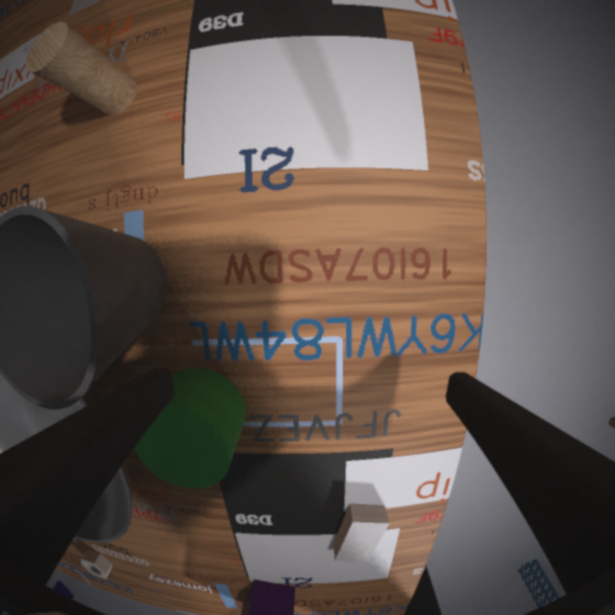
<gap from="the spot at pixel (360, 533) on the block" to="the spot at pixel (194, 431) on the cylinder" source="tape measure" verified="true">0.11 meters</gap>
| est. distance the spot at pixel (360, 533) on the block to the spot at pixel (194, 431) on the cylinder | 0.11 meters |
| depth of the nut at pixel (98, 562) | 0.167 meters |
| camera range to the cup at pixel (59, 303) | 0.106 meters |
